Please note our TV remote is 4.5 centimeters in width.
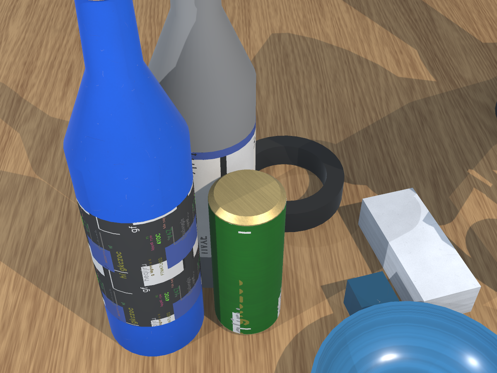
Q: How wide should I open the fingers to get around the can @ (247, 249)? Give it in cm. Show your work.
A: Depth ≈ 45.4 cm
Edges: (211, 252), (283, 252)
Size in the image = 283 − 211 = 72 px
Focal length ≈ 640 px
Physical size = depth × size in the image / focal length = 45.4 × 72 / 640 = 5.1 cm
